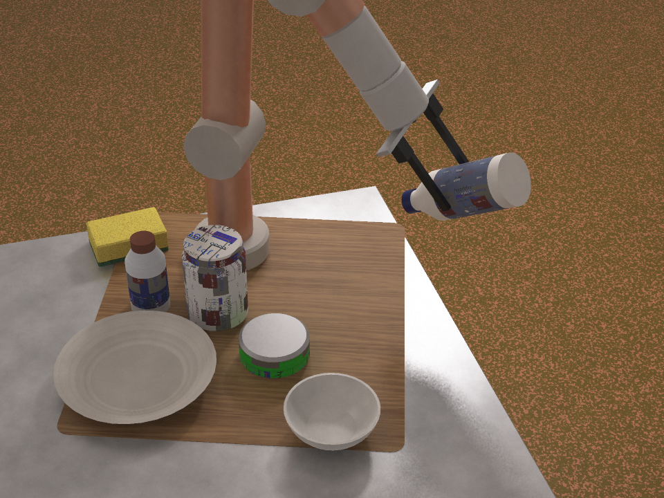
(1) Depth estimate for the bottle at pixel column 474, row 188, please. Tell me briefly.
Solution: About 115.4 cm.
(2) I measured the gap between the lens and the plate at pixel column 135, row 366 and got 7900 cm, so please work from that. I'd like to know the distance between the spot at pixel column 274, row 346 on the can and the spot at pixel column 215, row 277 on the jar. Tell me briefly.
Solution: Straight line: 10.7 cm.
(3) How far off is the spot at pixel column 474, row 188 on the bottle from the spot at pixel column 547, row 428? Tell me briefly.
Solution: About 91.5 cm, straight-line.
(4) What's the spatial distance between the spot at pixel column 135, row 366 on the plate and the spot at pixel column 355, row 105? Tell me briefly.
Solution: Just about 181.4 cm.
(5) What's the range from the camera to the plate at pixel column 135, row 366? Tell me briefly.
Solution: Roughly 119.4 cm. The 7900 cm figure must have the wrong number or unit.
